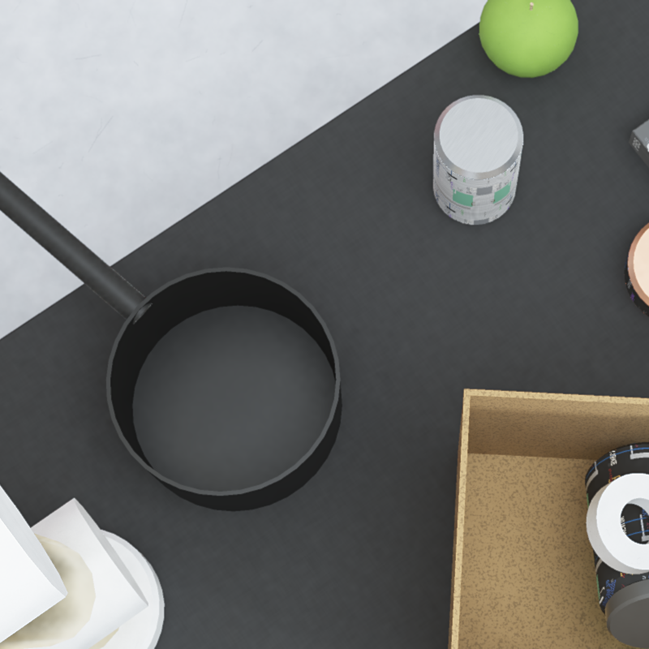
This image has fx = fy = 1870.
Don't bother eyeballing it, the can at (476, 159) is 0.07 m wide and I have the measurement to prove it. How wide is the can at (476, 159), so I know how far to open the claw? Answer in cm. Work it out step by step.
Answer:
True size = 7.0 cm, as given
Answer: 7.0 cm
